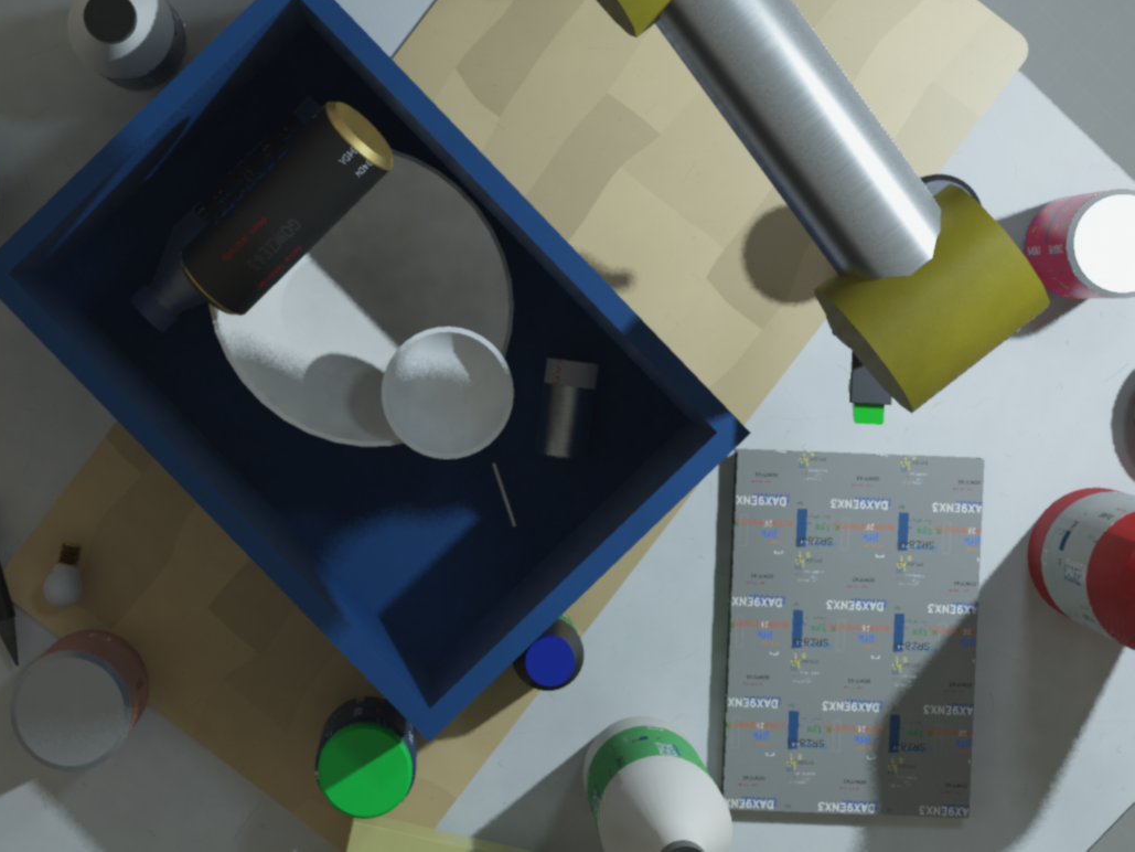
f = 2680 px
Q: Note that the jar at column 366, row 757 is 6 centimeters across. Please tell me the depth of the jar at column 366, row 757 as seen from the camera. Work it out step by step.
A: Real size = 6.0 cm (given)
Endpoints: (316, 757), (416, 757)
Size in pixels = 416 − 316 = 100 px
Depth = focal length × real size / size in pixels = 2680 × 6.0 / 100 = 160.8 cm
